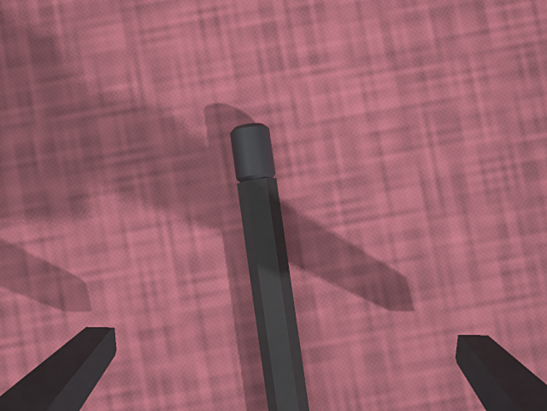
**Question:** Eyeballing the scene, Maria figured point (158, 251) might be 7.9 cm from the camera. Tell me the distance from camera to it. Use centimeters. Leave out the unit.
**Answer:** 10.4

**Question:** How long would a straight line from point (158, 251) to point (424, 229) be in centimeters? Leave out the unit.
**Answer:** 6.4

